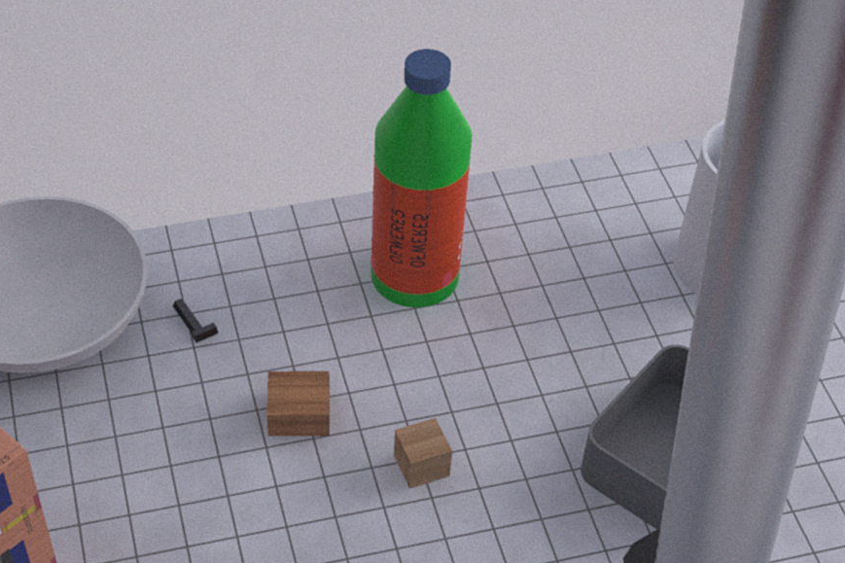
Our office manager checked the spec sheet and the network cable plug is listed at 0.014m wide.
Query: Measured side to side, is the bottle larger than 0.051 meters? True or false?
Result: true
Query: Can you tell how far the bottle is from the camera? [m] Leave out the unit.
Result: 0.996
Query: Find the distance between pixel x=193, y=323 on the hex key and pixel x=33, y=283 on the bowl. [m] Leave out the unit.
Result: 0.127
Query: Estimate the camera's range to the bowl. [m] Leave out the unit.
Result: 1.095
